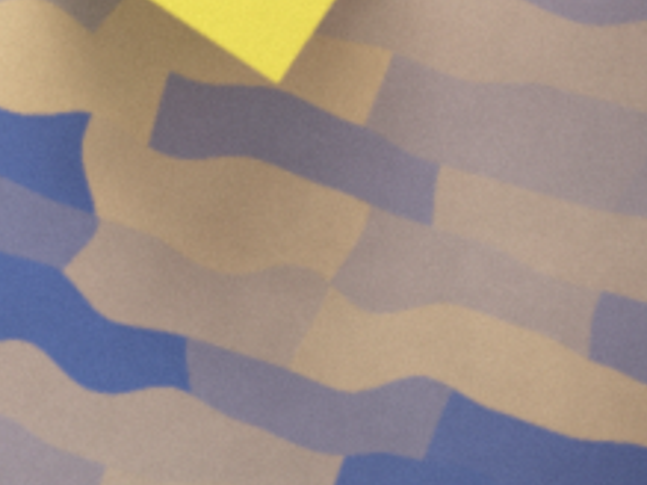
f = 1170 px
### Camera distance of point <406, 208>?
Its depth is about 18.1 cm.

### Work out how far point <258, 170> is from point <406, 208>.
It's about 2.3 cm.

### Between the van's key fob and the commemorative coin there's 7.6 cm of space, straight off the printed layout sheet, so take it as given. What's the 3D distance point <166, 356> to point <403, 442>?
My estimate is 4 cm.

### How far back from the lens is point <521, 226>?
Roughly 18.5 cm.

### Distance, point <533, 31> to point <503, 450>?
I get 6.5 cm.

